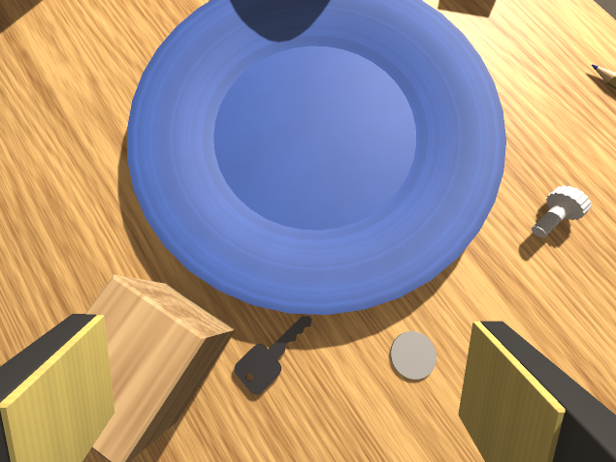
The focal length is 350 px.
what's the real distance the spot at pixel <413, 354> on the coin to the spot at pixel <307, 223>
Around 0.088 meters
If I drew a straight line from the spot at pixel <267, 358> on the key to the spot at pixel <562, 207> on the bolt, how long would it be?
Around 0.173 meters
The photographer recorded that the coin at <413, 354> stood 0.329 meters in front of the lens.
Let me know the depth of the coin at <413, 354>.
0.329 meters
